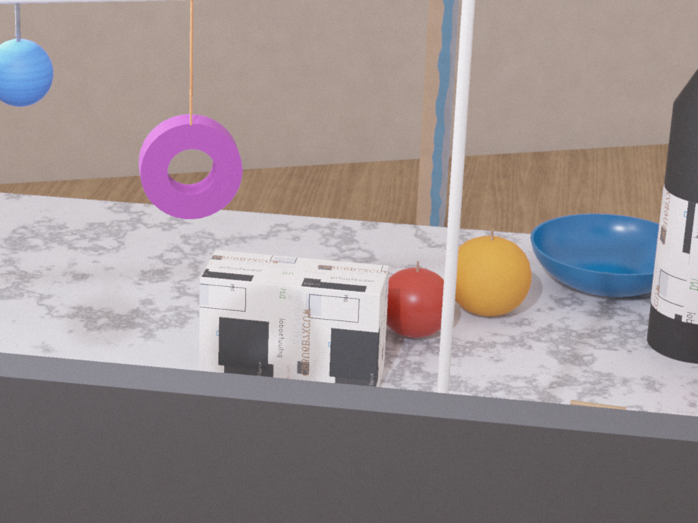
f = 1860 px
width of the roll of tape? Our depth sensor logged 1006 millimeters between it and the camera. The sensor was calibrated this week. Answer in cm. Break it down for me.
Distance from the camera = 100.6 cm (given)
Endpoints: (141, 180), (239, 153)
Apparent size = √((239 - 141)² + (180 - 153)²) = 102 px
Actual size = distance from the camera × apparent size / focal length = 100.6 × 102 / 1860 = 5.5 cm
